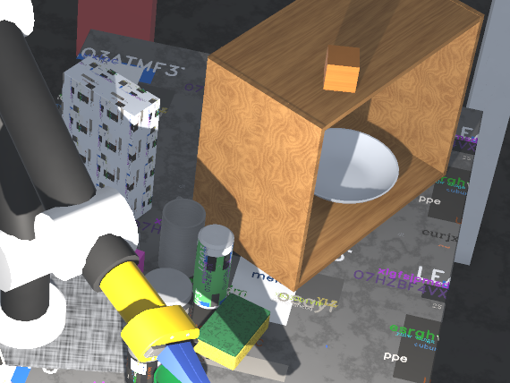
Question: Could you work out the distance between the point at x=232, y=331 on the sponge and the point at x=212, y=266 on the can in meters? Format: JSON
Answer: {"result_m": 0.1}

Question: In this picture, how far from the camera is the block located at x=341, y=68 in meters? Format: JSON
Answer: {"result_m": 2.45}

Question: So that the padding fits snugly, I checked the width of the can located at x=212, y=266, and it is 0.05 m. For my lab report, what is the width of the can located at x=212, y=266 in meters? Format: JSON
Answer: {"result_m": 0.05}

